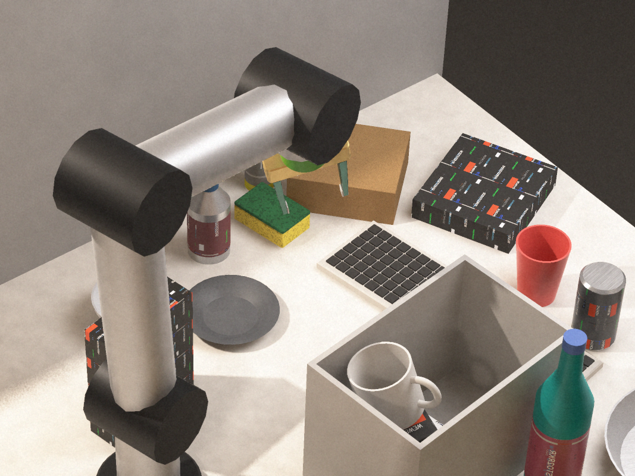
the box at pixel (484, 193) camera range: 319cm
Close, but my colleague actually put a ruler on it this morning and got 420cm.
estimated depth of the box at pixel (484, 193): 420cm
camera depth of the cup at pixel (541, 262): 394cm
